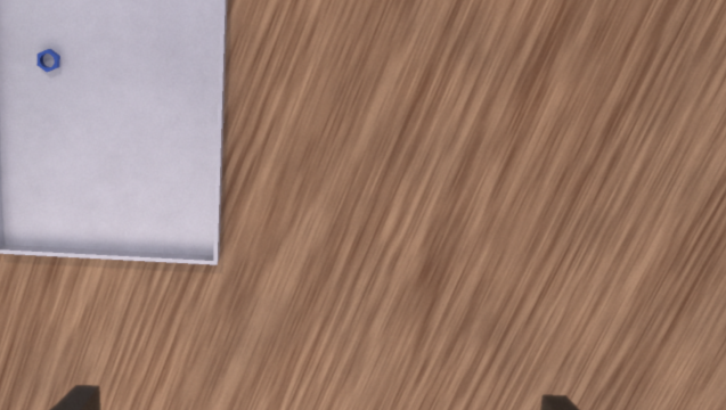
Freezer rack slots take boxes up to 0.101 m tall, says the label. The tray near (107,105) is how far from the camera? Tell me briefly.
The tray near (107,105) sits 0.402 m from the camera.

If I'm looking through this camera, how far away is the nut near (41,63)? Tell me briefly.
Measured from the camera, the nut near (41,63) is 0.391 m away.

